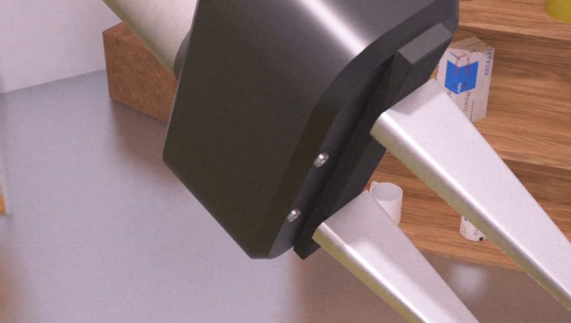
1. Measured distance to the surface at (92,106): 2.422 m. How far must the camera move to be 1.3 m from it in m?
1.122 m
